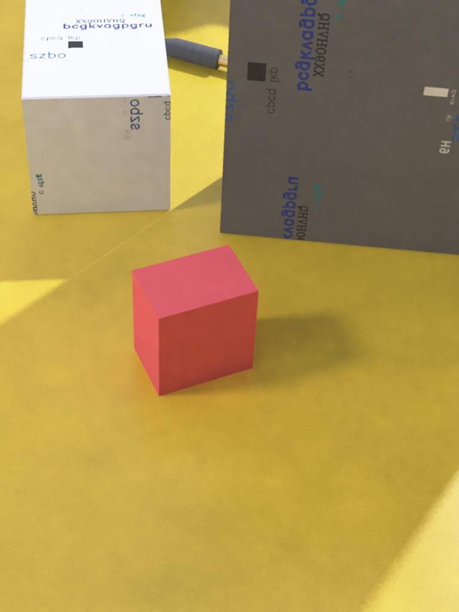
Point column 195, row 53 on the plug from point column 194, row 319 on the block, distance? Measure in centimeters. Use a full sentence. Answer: The Euclidean distance from point column 195, row 53 on the plug to point column 194, row 319 on the block measures 24.3 centimetres.
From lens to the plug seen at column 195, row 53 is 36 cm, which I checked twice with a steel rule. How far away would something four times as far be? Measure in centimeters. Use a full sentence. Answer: Going by the figure you gave, it's 144 centimetres.
